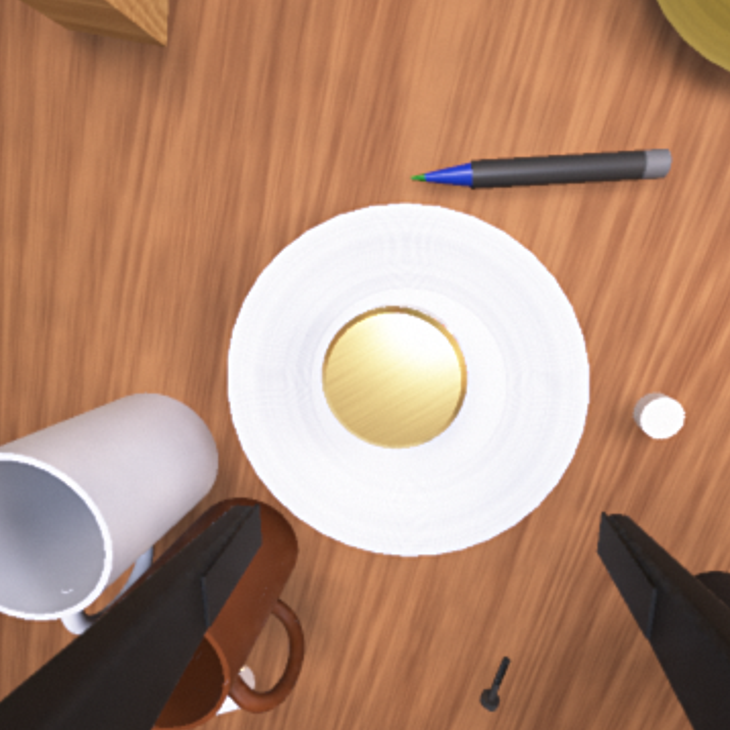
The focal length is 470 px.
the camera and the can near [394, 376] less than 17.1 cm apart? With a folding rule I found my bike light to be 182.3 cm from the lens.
no
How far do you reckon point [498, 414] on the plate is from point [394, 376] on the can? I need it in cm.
8 cm
